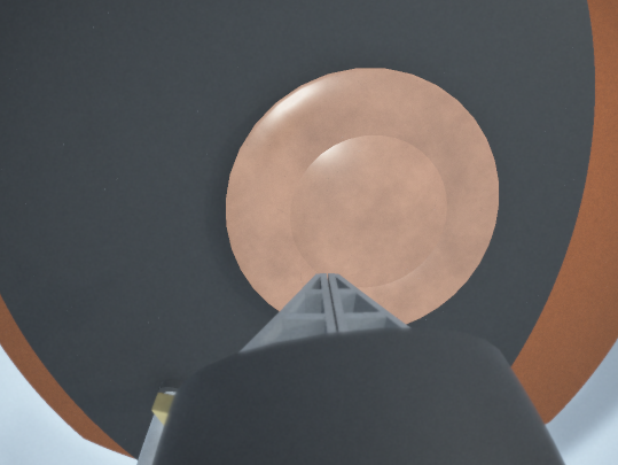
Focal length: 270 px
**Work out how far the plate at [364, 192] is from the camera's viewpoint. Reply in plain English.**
The camera depth at the plate at [364, 192] is 23.7 centimeters.

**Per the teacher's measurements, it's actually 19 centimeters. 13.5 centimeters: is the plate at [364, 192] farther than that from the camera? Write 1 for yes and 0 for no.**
1

